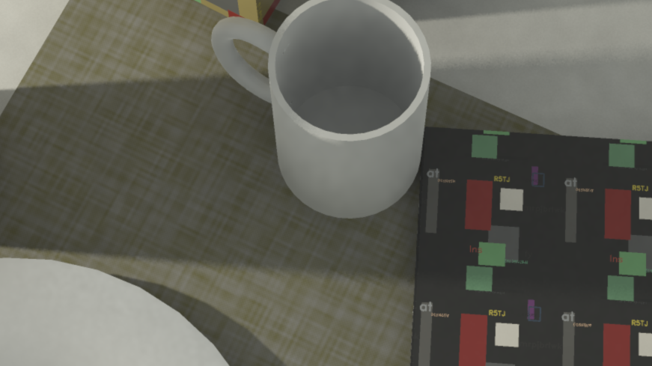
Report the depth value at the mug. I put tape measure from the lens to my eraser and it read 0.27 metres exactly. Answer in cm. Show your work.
True span ≈ 7.7 cm
Opposite edges: (275, 130), (427, 46)
Span in the image = √((427 − 275)² + (130 − 46)²) = 174 px
Focal length ≈ 1720 px
Distance = focal length × true span ÷ span in the image = 1720 × 7.7 ÷ 174 = 76.1 cm
